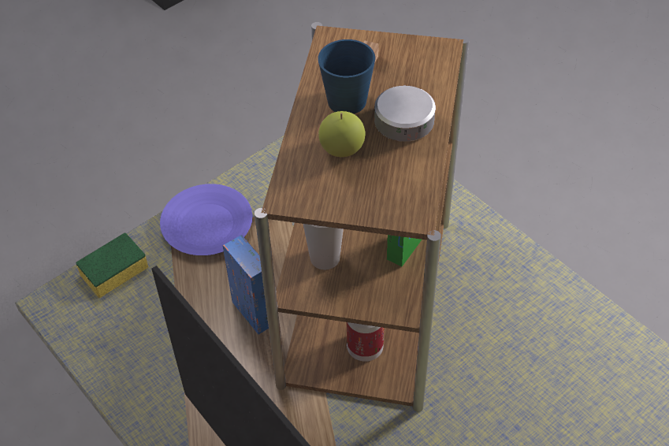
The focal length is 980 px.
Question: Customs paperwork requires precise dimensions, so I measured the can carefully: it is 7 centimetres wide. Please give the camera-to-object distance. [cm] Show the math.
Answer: Real size ≈ 7.0 cm (from the question)
Opposite edges: (374, 113), (434, 113)
Apparent size = 434 - 374 = 60 px
Distance from the camera = focal length · real size / apparent size = 980 · 7.0 / 60 = 114.3 cm
